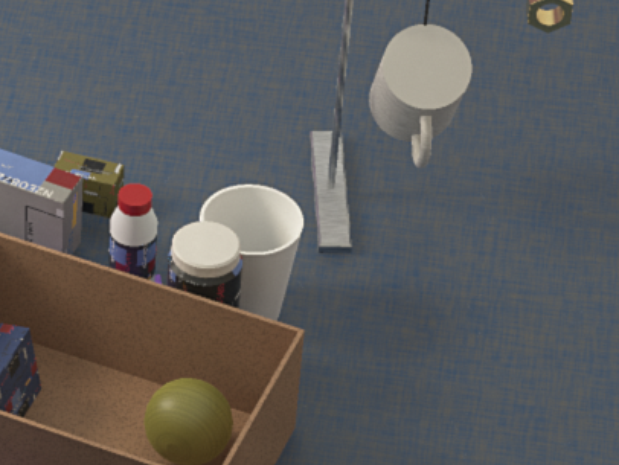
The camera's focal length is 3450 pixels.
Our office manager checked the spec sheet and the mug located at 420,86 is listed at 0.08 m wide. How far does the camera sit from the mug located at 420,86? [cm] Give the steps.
True span ≈ 8.0 cm (from the question)
Edges: (378, 71), (455, 109)
Span in the image = √((455 - 378)² + (109 - 71)²) = 86 px
Depth = focal length × true span / span in the image = 3450 × 8.0 / 86 = 320.9 cm
